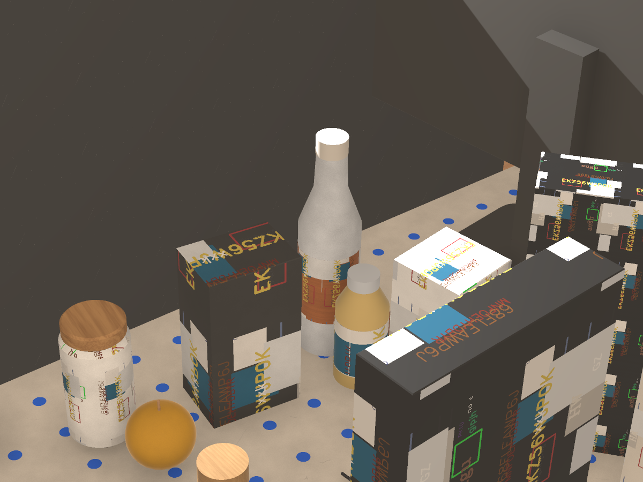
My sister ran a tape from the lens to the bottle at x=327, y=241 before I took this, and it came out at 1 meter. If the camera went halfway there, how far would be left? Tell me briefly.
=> It works out to 0.5 meters.
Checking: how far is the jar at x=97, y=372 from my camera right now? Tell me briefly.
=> Depth: 0.927 meters.
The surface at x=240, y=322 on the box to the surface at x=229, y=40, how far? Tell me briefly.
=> It comes to 0.342 meters.
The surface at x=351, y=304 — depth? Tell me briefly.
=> 0.993 meters from the camera.
